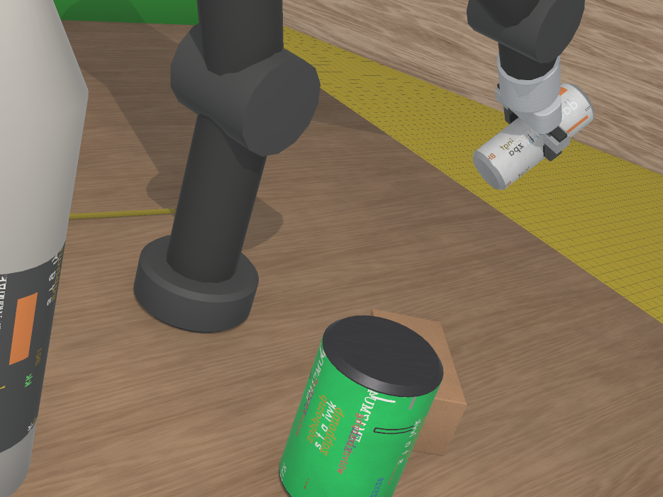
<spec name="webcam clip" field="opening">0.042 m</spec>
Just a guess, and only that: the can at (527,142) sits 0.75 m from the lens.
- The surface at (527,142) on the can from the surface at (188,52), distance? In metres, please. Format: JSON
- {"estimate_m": 0.484}
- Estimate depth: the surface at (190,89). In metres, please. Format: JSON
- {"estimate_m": 0.623}
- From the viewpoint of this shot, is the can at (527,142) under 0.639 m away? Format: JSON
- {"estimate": false}
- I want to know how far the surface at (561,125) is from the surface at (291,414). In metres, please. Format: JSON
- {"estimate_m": 0.52}
